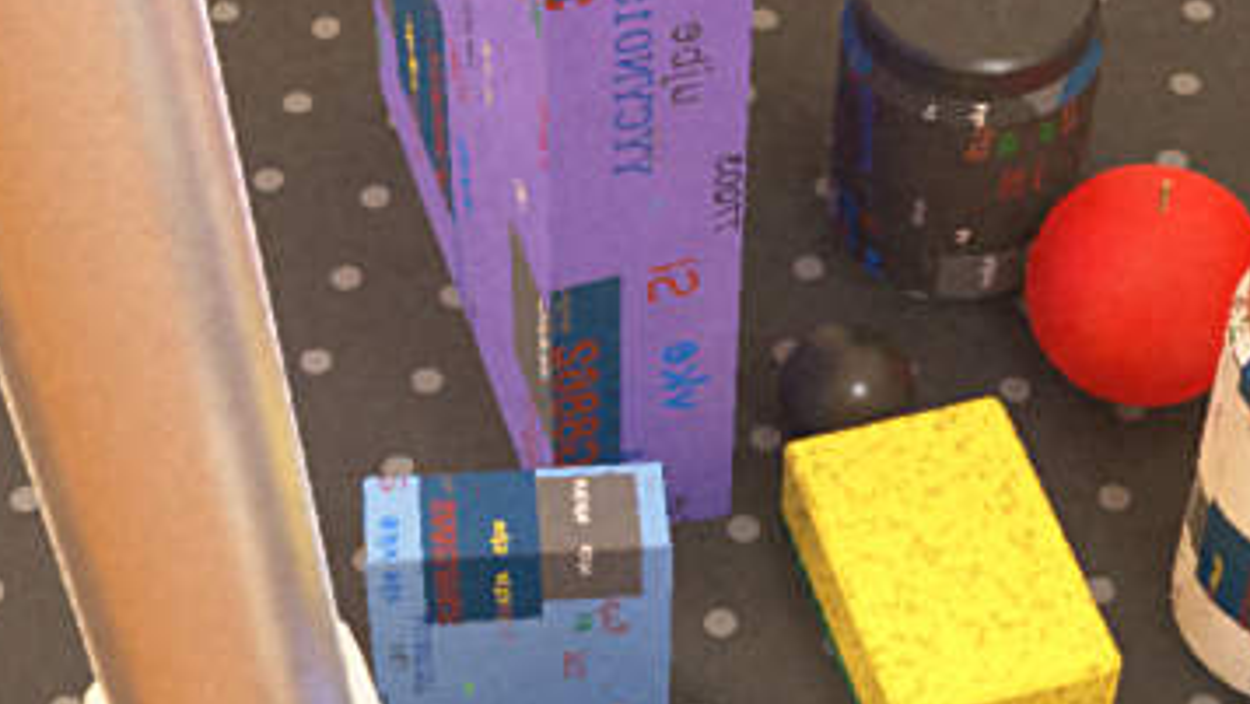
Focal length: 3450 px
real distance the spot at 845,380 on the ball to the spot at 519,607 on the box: 137 mm
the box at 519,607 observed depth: 876 mm
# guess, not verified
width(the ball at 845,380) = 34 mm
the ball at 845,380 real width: 37 mm
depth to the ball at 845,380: 958 mm
